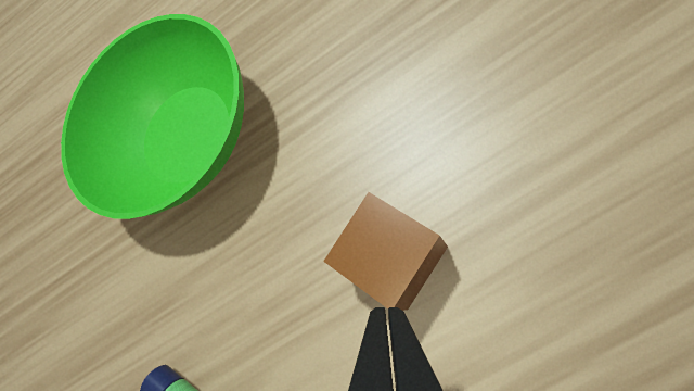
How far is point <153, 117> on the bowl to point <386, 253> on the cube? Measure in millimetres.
That's roughly 187 millimeters.

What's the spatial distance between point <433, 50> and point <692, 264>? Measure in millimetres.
Just about 146 millimeters.

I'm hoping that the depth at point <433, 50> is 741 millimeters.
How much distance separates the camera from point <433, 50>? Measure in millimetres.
Somewhere near 212 millimeters.

